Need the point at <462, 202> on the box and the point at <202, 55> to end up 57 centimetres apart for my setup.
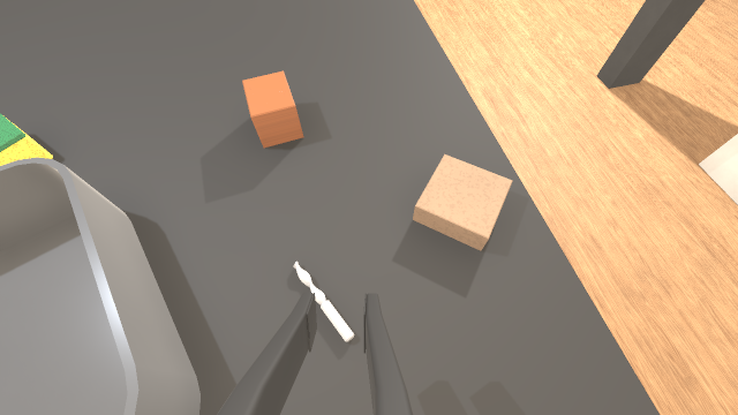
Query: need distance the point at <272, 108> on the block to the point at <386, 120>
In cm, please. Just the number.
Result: 12.8
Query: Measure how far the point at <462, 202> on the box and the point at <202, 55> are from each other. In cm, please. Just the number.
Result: 40.6
